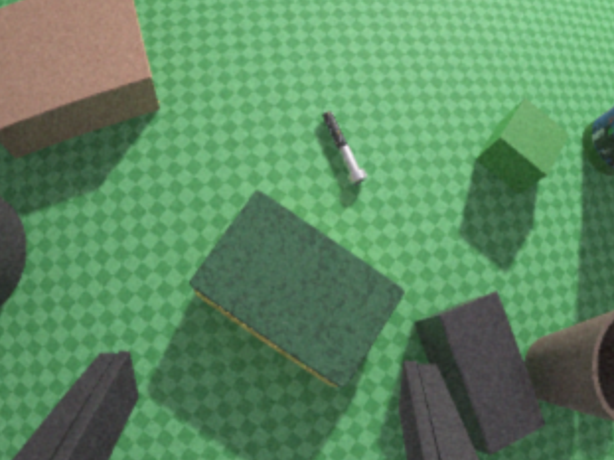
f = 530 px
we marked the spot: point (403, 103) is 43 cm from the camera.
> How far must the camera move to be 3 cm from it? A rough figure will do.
Going by the figure you gave, it's 40 cm.
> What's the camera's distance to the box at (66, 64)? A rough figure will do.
The depth is 35 cm.
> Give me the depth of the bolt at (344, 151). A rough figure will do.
That's 40 cm.
